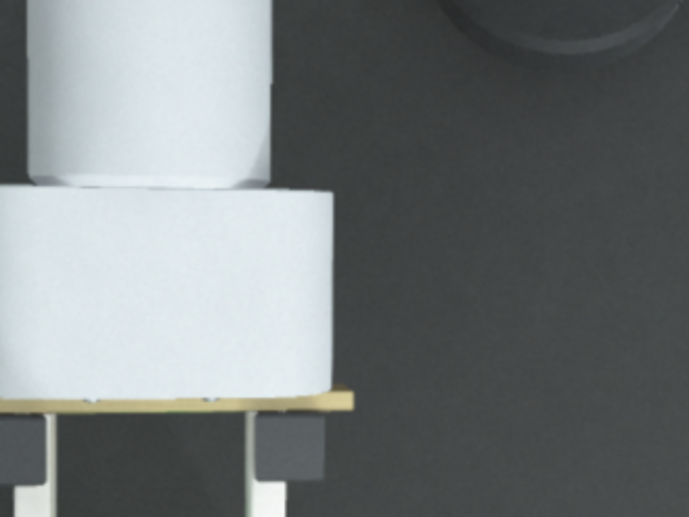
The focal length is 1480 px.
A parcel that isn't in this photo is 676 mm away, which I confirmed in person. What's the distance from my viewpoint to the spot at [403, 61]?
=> 601 mm.
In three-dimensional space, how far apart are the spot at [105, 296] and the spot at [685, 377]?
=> 259 mm.
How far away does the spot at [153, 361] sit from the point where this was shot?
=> 425 mm.
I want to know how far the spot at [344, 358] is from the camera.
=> 587 mm.
